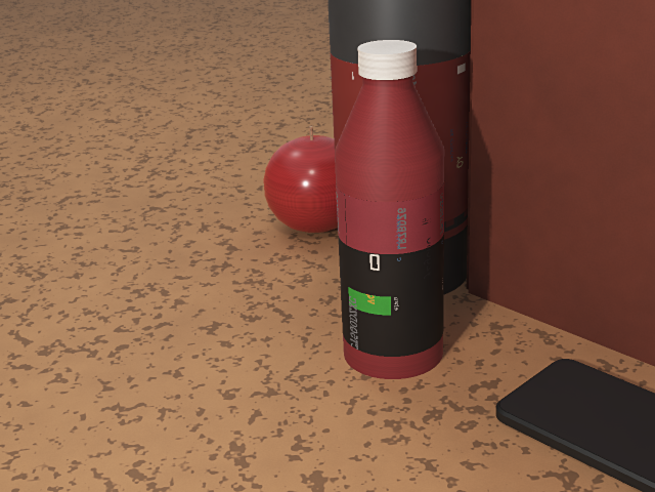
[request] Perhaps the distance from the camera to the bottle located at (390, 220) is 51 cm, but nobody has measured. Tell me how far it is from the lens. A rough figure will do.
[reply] About 50 cm.
